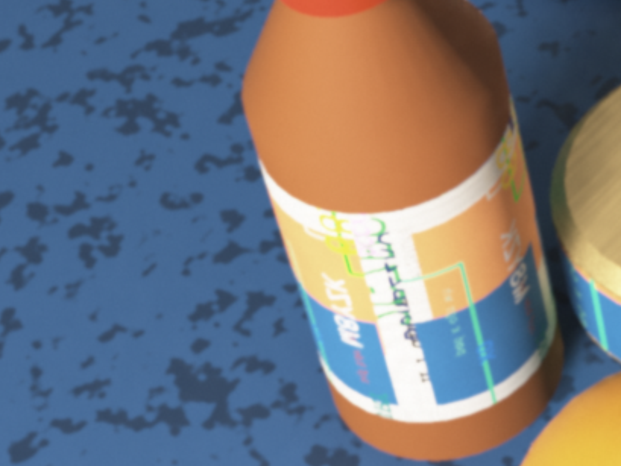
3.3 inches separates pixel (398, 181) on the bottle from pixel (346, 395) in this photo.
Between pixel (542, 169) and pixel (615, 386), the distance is 5.8 inches.
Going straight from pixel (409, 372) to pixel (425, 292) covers 1.1 inches.
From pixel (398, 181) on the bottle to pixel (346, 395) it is 3.3 inches.
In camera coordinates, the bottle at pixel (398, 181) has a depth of 23.2 inches.
